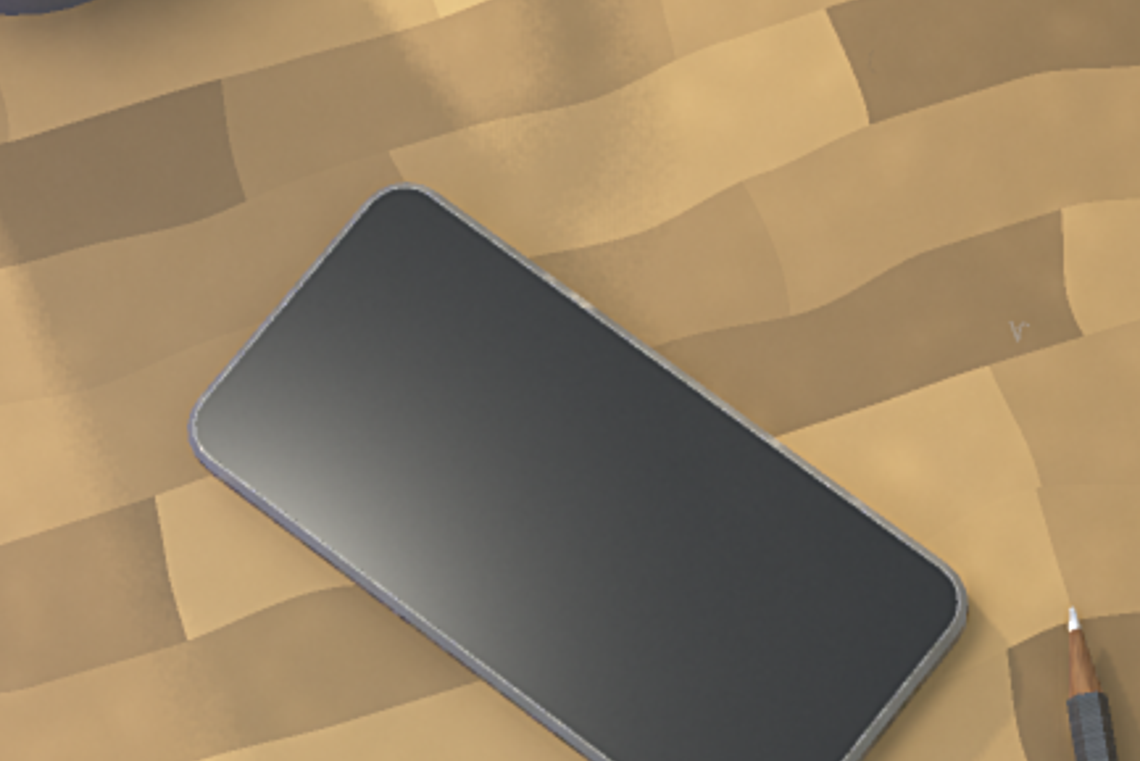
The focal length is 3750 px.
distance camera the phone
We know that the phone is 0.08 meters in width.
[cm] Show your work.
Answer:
True span ≈ 8.0 cm (given)
Endpoints: (467, 665), (688, 374)
Span in pixels = √((688 − 467)² + (665 − 374)²) = 365 px
Distance from the camera = focal length × true span ÷ span in pixels = 3750 × 8.0 ÷ 365 = 82.2 cm
